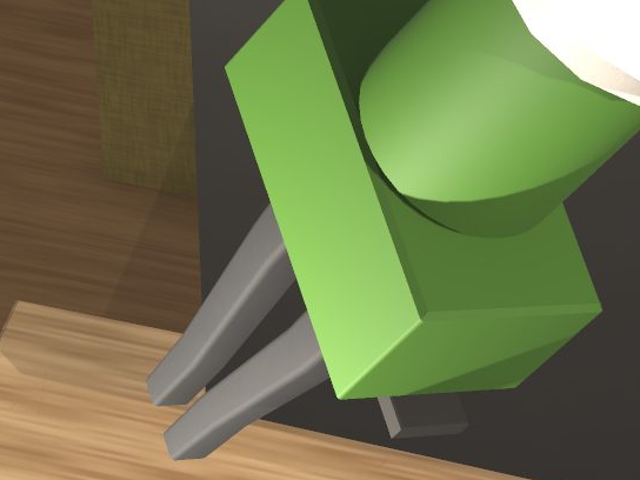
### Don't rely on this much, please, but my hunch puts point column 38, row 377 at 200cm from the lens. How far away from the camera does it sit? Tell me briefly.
Along the camera's viewing axis, point column 38, row 377 is 158.7cm out.

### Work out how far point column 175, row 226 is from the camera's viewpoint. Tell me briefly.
In camera coordinates, point column 175, row 226 has a depth of 276cm.

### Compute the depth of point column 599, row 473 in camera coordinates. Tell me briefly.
The z-distance from the camera to point column 599, row 473 is 140cm.

